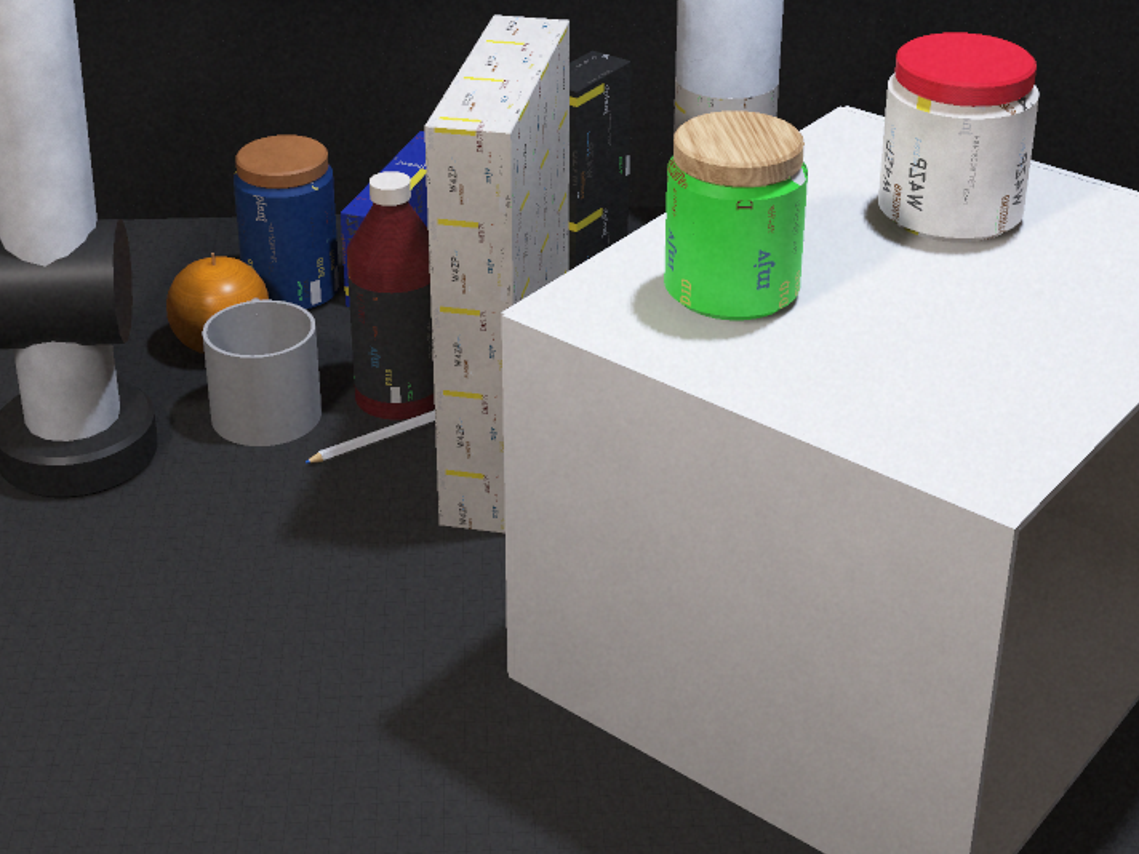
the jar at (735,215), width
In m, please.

I'd say 0.075 m.

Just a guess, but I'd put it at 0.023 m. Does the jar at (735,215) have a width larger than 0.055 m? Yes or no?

Yes.

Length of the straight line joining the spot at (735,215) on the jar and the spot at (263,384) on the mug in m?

The distance is about 0.491 m.

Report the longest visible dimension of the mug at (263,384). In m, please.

Somewhere around 0.115 m.

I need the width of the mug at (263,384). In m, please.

Probably around 0.081 m.

